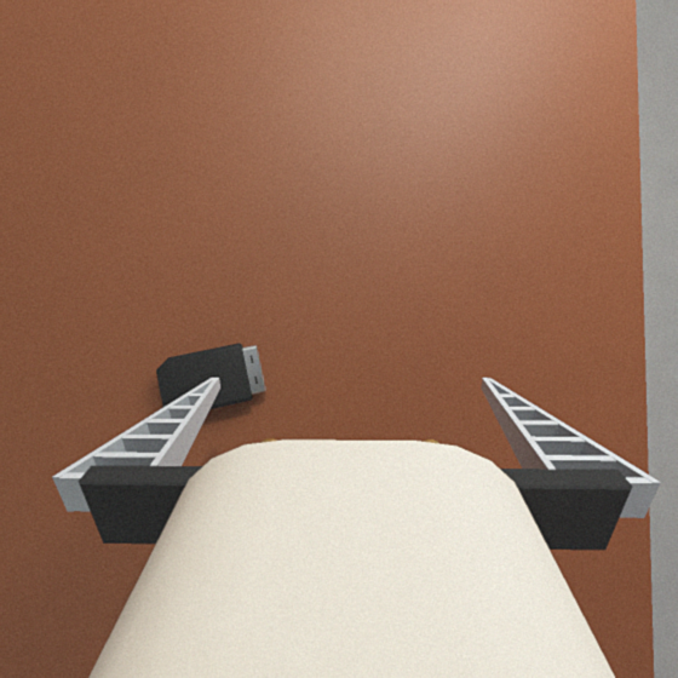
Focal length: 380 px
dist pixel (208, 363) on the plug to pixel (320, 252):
74 mm
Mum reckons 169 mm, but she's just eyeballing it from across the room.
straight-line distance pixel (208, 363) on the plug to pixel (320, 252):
74 mm
